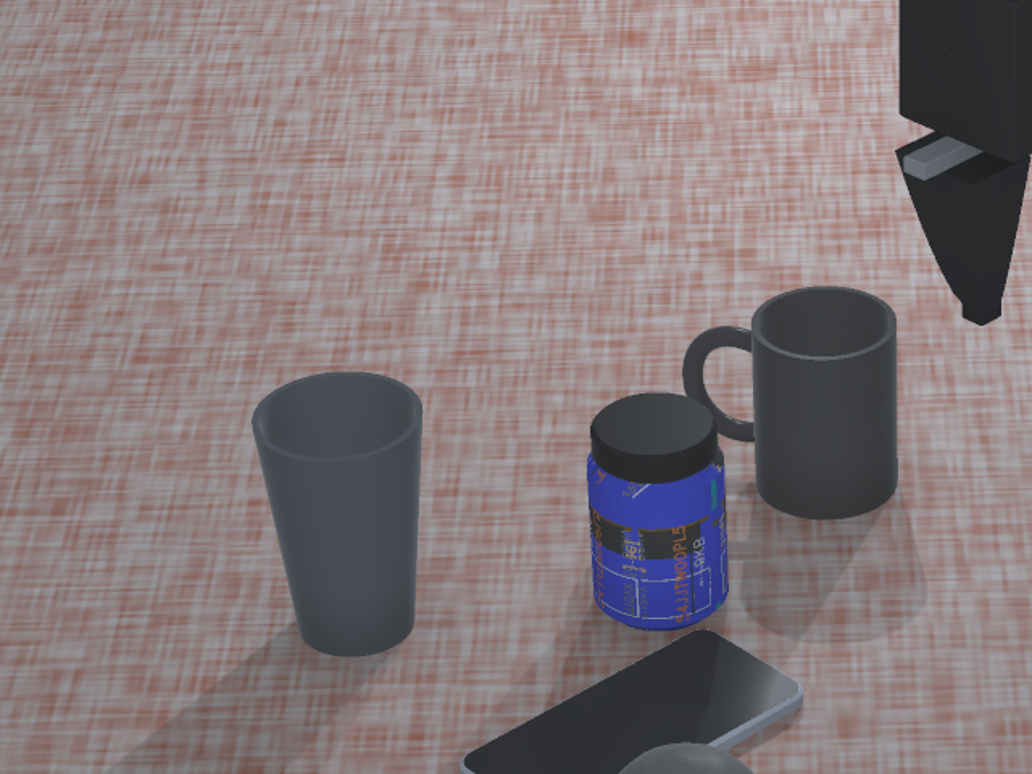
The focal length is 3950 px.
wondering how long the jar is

0.11m.

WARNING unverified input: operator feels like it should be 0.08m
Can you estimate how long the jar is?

0.11m.

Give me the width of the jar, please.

0.06m.

